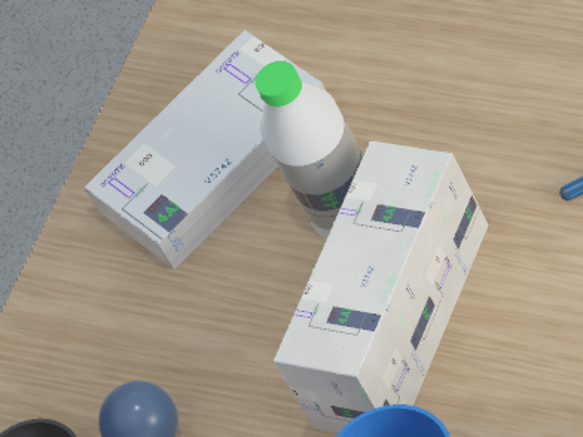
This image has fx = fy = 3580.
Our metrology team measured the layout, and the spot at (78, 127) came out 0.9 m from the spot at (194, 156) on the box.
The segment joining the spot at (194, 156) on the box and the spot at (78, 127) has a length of 0.9 m.
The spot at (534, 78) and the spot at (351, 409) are 0.2 m apart.
